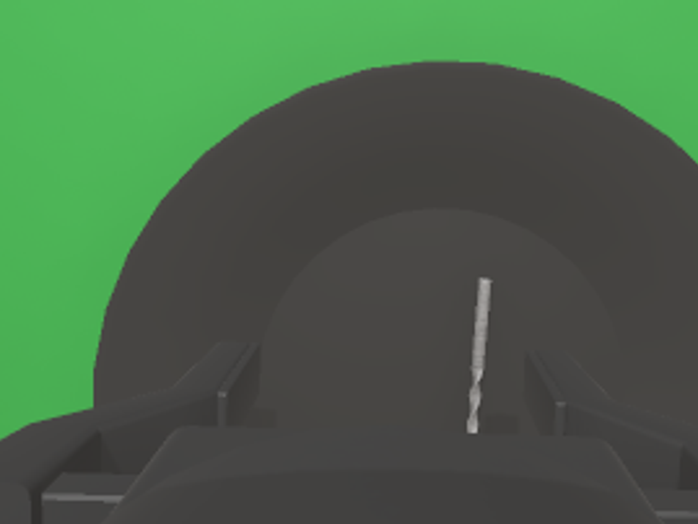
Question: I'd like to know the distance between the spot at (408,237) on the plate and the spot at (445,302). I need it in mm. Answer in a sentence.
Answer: The vector from the spot at (408,237) on the plate to the spot at (445,302) has a length of 25 mm.

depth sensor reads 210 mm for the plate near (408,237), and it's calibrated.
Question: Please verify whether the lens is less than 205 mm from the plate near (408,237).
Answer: no

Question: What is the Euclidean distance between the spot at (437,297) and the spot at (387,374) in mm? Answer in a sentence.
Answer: The segment joining the spot at (437,297) and the spot at (387,374) has a length of 32 mm.

